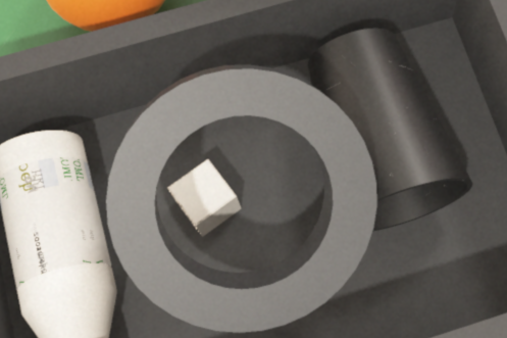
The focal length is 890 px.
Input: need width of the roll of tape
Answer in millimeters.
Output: 115 mm
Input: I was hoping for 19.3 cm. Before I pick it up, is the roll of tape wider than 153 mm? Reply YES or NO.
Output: NO
